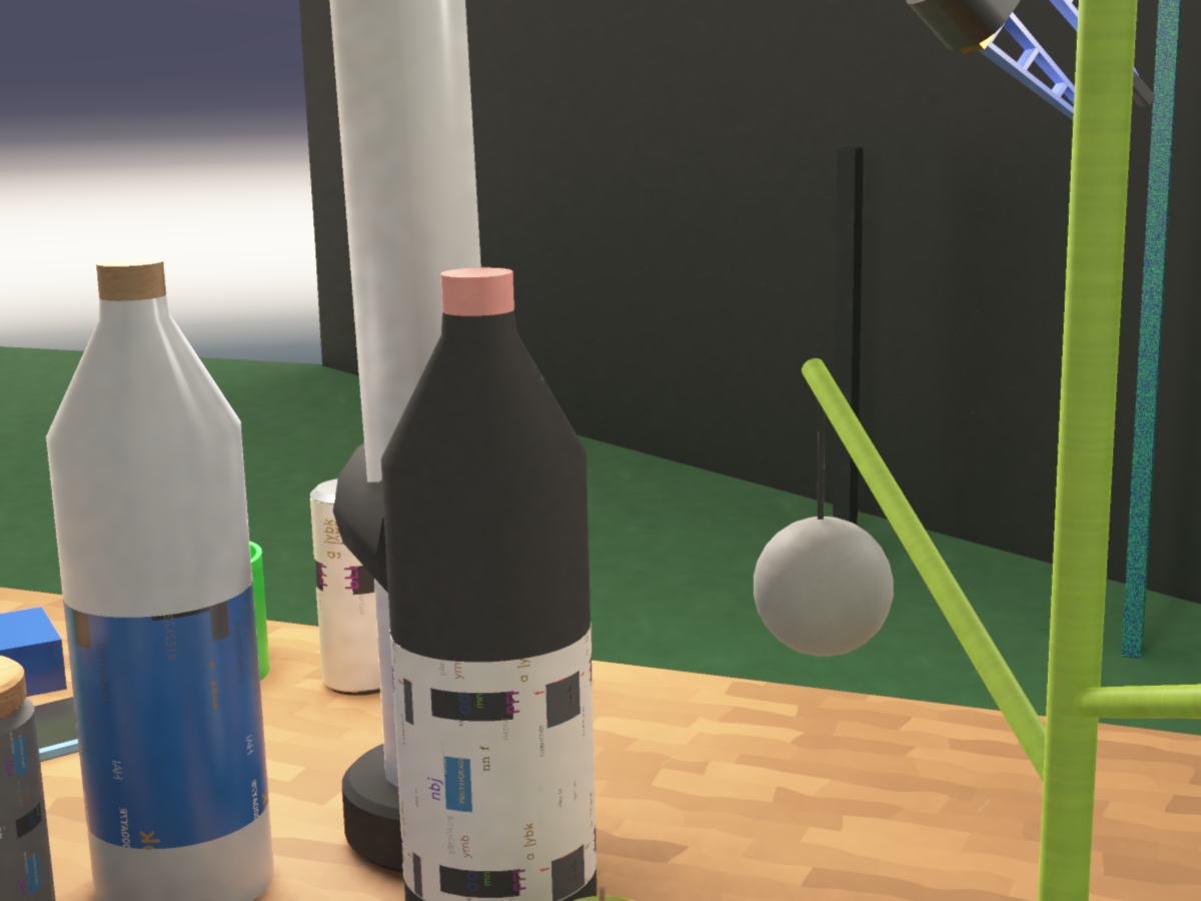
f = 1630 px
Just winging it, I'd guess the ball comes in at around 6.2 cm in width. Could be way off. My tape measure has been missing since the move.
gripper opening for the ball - 4.7 cm
